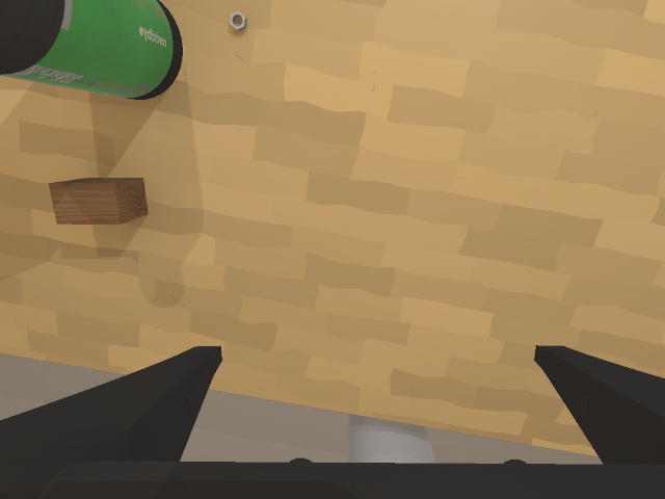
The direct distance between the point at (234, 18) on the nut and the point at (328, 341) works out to 24.6 cm.
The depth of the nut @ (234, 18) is 25.2 cm.
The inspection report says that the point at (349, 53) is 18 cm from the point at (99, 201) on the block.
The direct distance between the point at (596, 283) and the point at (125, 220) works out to 32.4 cm.
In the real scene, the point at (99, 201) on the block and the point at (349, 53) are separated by 18 cm, point to point.
